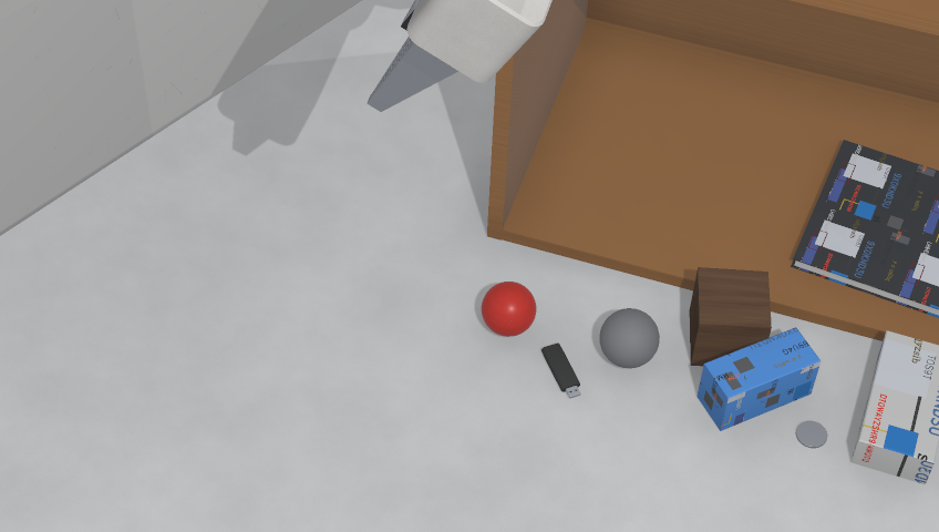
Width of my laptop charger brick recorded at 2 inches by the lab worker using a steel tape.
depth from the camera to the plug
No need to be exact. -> 47 inches
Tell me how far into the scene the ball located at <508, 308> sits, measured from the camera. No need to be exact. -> 47 inches
